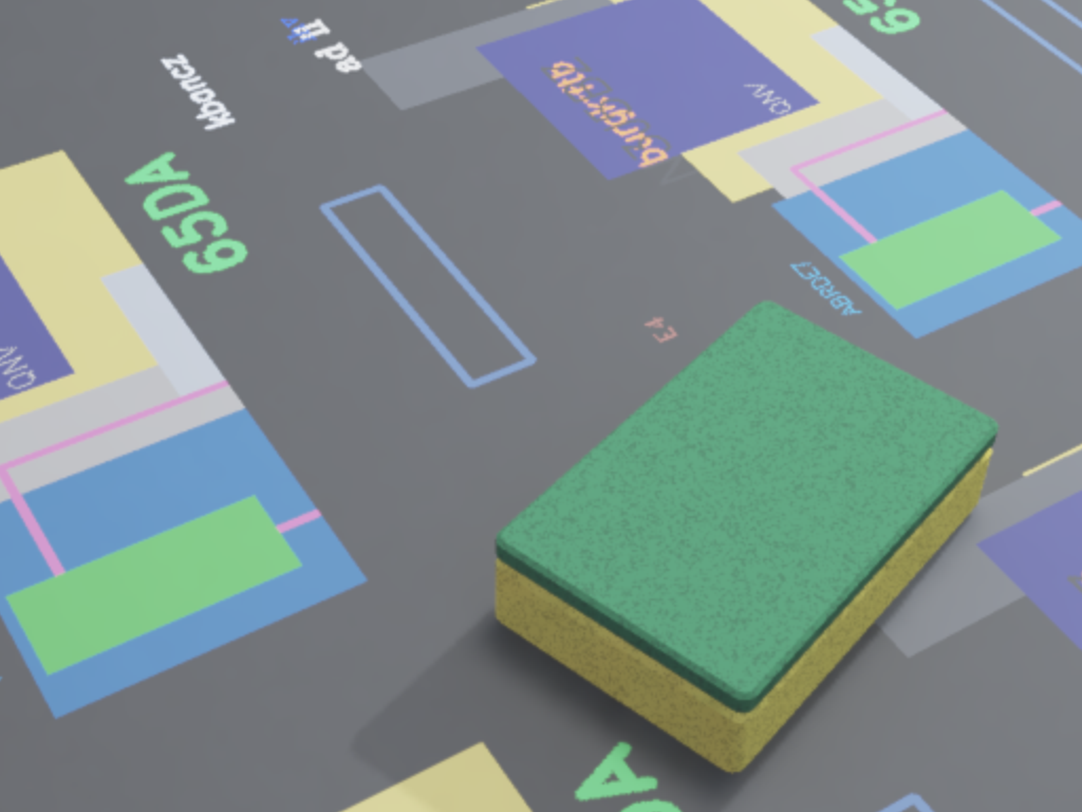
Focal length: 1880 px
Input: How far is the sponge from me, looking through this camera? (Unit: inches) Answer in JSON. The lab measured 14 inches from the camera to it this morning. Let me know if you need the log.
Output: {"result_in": 14}
